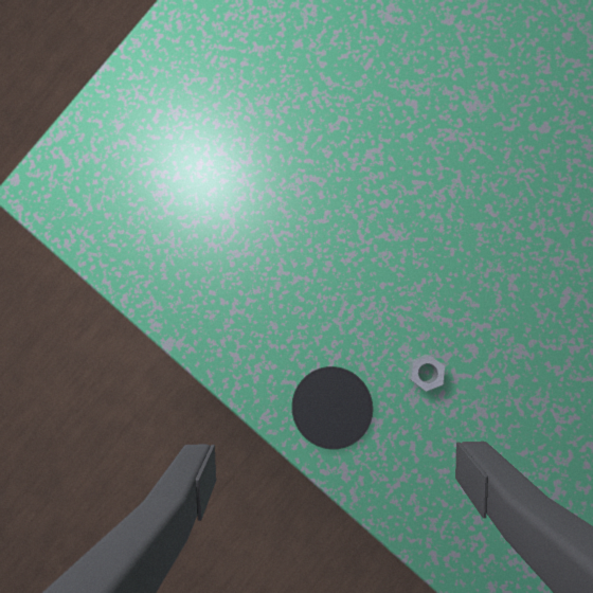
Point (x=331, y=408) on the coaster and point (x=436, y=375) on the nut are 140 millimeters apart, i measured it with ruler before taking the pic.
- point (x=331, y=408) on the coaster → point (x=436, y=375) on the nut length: 140 millimeters
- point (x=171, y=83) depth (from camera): 587 millimeters
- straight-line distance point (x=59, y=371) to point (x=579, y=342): 1649 millimeters
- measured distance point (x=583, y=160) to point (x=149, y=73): 620 millimeters
